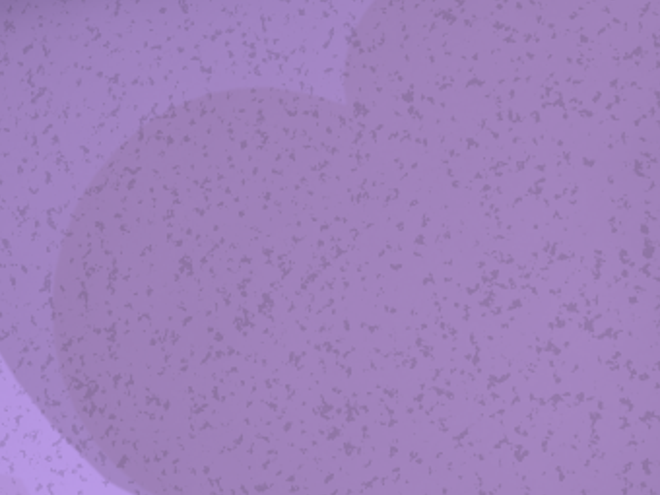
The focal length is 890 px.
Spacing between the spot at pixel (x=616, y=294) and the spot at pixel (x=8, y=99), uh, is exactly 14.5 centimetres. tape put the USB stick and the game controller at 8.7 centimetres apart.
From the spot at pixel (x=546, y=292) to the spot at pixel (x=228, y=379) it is 6.9 centimetres.
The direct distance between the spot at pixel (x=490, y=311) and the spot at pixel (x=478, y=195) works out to 2.3 centimetres.
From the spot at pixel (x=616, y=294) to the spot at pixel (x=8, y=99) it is 14.5 centimetres.
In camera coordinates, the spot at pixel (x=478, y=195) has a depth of 17.7 centimetres.
